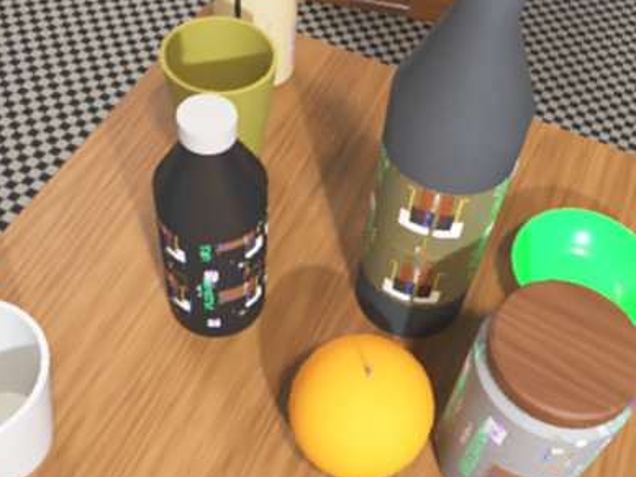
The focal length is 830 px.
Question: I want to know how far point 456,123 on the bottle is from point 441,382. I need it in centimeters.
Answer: 20.2

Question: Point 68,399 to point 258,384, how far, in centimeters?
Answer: 11.4

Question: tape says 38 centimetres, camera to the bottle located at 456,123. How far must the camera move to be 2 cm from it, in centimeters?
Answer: 36

